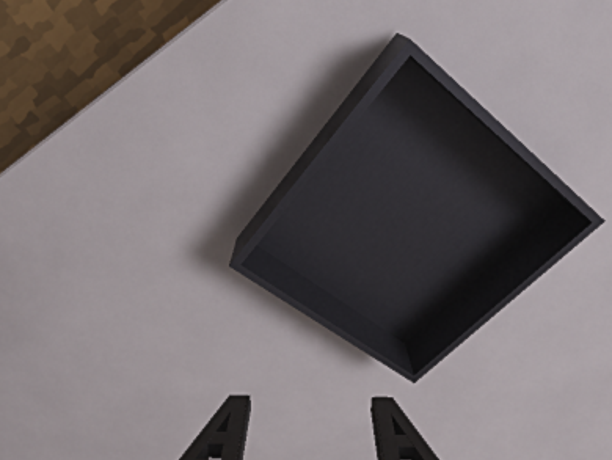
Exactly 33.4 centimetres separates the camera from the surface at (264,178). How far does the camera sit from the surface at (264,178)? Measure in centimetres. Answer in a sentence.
The camera is 33.4 centimeters from the surface at (264,178).
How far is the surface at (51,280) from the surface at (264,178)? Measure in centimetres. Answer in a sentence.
It comes to 18.5 centimeters.
